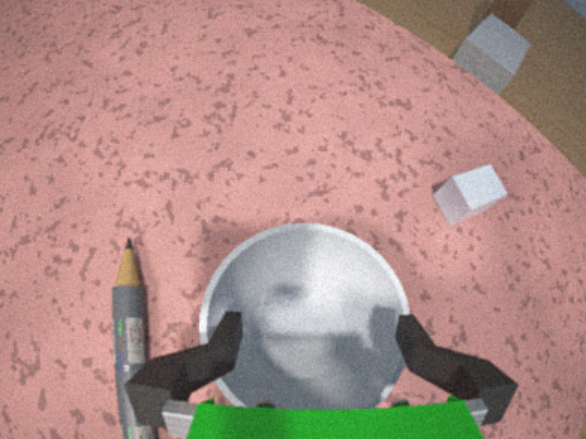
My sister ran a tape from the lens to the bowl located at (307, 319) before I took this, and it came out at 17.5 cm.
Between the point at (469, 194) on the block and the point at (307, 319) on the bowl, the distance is 12.3 cm.
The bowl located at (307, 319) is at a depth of 17.5 cm.
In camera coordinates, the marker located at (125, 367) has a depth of 14.1 cm.
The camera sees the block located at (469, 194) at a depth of 19 cm.
